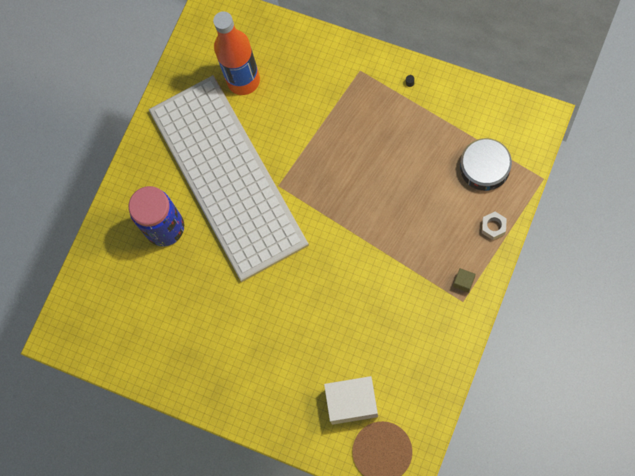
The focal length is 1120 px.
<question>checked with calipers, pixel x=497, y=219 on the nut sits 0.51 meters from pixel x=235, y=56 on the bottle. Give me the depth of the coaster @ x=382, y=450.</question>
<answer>1.78 meters</answer>
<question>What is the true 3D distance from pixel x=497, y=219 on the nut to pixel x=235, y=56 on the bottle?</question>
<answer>0.51 meters</answer>
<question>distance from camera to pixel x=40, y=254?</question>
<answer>2.76 meters</answer>
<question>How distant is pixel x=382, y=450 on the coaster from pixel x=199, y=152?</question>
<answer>0.59 meters</answer>
